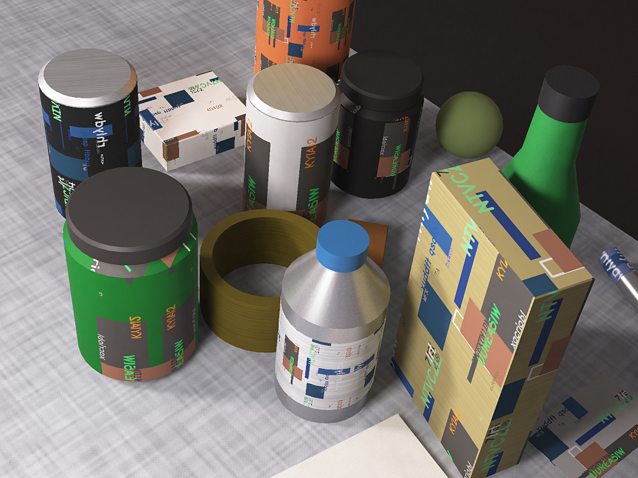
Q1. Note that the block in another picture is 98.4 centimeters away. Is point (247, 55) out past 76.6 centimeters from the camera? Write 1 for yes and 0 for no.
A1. 1

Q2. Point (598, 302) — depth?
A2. 73.2 centimeters

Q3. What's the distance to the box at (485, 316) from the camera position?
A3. 53.6 centimeters

